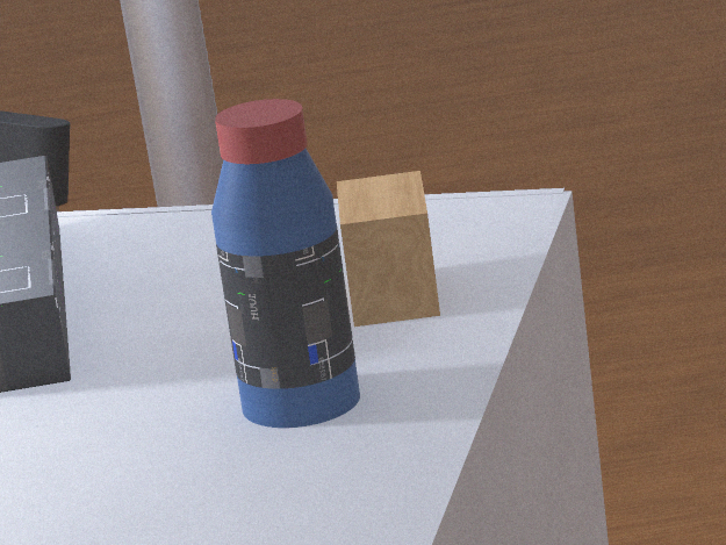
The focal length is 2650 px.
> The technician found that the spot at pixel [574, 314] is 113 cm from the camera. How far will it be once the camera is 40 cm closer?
73 cm
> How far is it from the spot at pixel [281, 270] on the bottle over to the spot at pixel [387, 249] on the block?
10 cm
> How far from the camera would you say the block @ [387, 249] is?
101.3 cm
